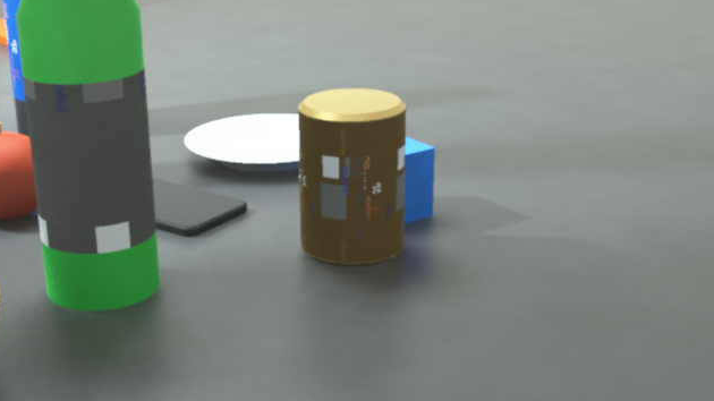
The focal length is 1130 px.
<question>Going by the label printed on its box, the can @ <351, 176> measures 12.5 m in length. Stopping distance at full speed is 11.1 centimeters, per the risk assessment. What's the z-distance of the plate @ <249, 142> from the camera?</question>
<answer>105 centimeters</answer>
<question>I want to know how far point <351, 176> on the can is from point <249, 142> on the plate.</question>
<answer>30.9 centimeters</answer>
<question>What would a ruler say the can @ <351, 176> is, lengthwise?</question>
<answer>It looks closer to 12.5 centimeters, so I'd double-check that 12.5 m.</answer>
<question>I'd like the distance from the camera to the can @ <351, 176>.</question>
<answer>75.3 centimeters</answer>
